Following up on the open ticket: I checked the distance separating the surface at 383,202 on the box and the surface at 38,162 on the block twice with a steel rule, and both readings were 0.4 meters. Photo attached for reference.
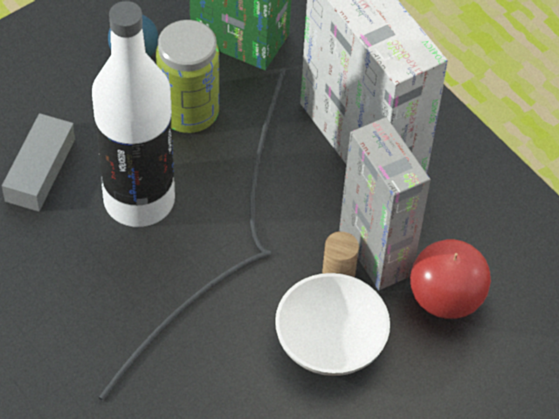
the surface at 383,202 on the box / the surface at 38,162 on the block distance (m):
0.4
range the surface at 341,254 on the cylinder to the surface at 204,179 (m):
0.2
